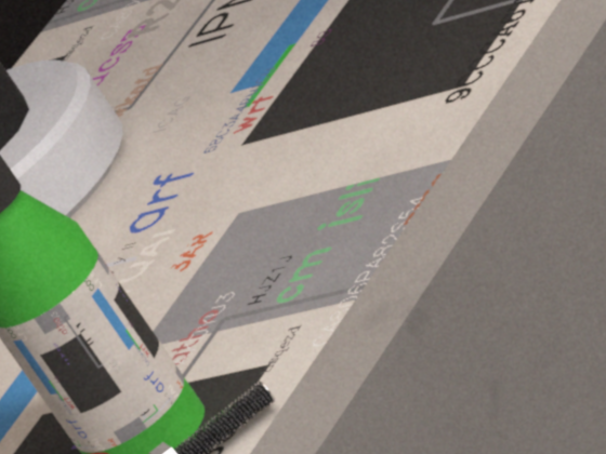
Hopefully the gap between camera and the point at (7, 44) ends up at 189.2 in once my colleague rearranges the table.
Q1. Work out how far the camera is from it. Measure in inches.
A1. 176.5 in.

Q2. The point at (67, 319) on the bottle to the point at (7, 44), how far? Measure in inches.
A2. 111.8 in.

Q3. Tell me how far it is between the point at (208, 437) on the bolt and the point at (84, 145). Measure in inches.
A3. 12.5 in.

